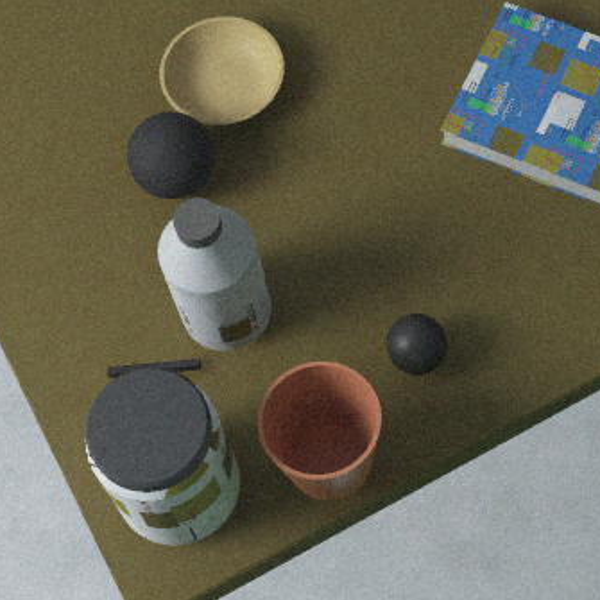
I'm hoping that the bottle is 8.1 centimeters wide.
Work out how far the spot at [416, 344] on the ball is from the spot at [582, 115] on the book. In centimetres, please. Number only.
22.3
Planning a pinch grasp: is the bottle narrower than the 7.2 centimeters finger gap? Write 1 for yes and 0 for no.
1
